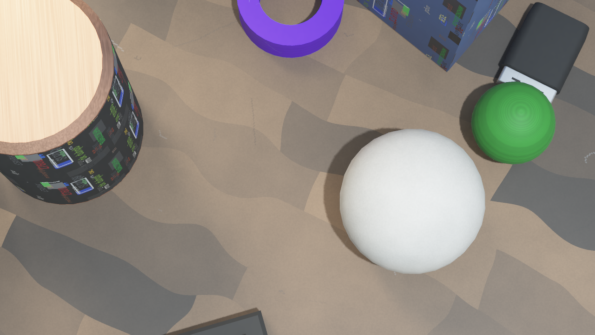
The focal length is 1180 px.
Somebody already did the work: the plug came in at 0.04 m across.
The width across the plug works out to 0.04 m.
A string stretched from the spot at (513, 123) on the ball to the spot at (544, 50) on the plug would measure 0.07 m.
